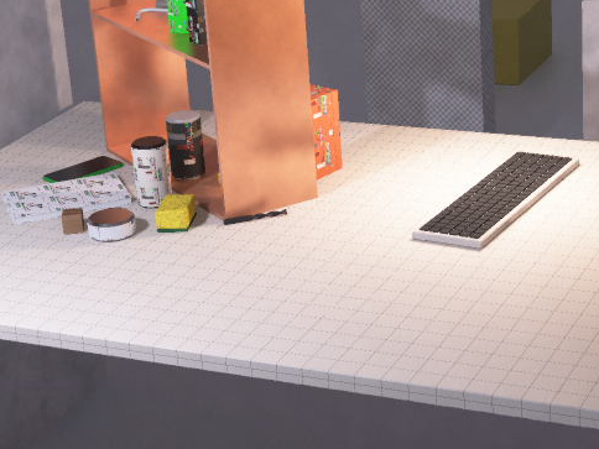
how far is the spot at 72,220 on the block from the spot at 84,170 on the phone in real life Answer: around 0.32 meters
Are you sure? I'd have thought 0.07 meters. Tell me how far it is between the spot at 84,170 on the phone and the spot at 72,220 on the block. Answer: around 0.32 meters
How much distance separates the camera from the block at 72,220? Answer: around 3.1 meters
